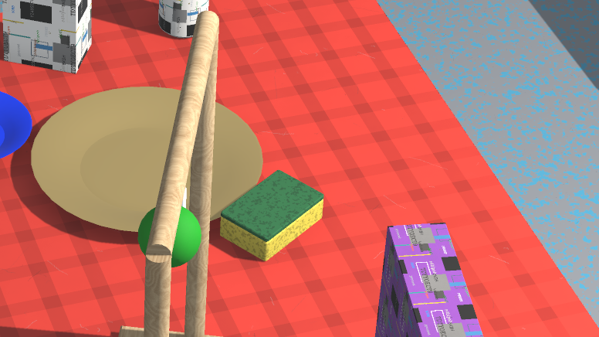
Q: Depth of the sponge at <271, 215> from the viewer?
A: 2.42 m
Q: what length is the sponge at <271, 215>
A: 0.11 m
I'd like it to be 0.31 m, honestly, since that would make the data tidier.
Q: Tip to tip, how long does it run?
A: 0.11 m
